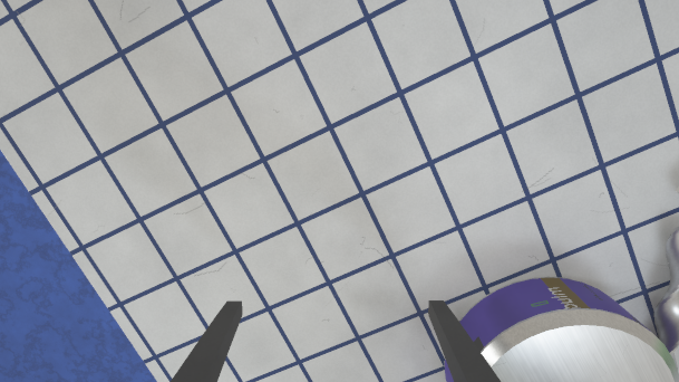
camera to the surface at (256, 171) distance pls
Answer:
It's about 18cm away.
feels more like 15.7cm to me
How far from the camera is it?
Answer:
Depth: 18cm.
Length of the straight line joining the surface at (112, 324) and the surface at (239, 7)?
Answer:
I get 122.4cm.
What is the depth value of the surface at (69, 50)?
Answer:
The surface at (69, 50) sits about 17cm away.
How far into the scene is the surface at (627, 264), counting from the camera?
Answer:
It's roughly 18.5cm from the lens.
